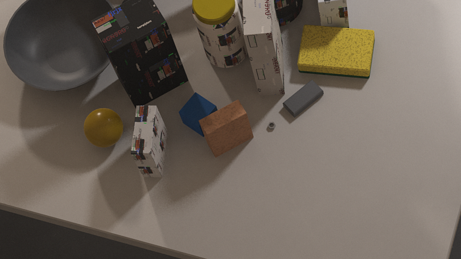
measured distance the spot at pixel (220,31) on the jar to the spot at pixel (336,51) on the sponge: 0.2 m.
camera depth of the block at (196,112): 1.8 m.
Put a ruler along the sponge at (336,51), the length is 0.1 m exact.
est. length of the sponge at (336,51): 0.1 m.
